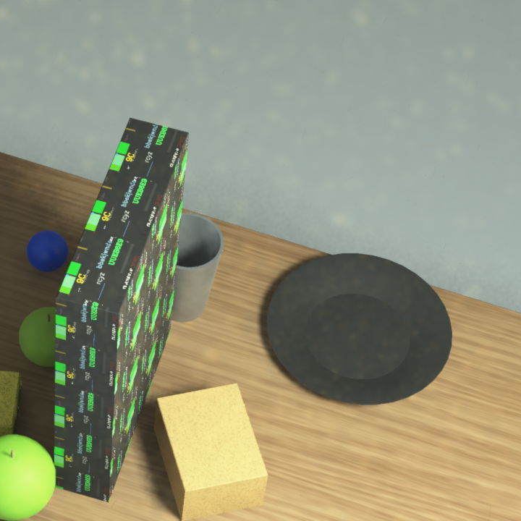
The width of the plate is 18 cm.
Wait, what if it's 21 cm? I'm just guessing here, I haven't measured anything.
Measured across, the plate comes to 18 cm.
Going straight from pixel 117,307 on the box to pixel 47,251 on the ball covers 38 cm.
